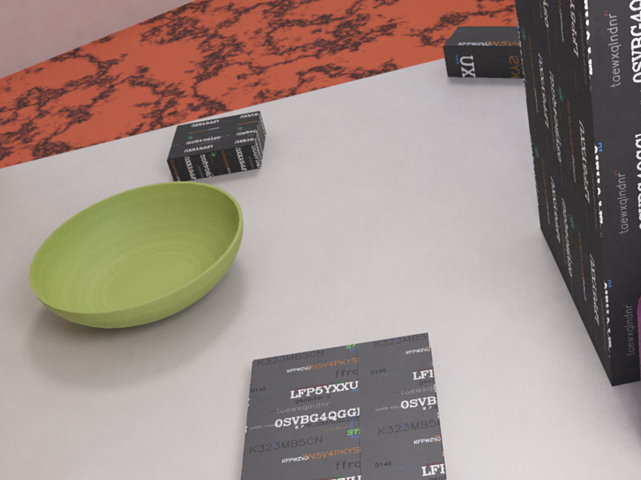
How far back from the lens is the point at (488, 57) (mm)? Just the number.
1029
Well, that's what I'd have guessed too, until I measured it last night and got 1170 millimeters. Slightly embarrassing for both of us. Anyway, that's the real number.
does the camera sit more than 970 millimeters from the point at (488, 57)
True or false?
True
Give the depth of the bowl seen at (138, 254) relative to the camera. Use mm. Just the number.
1024
